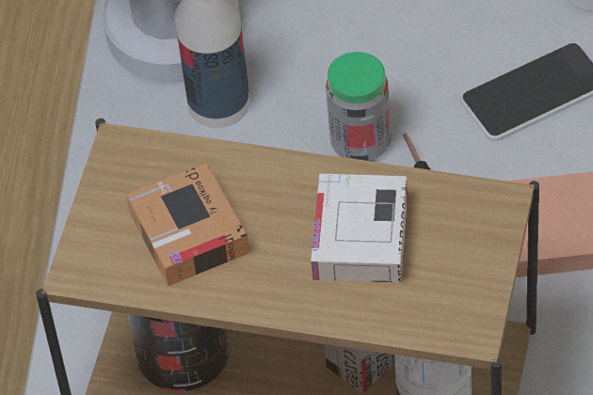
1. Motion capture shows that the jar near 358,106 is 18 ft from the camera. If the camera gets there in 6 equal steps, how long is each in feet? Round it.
3 ft
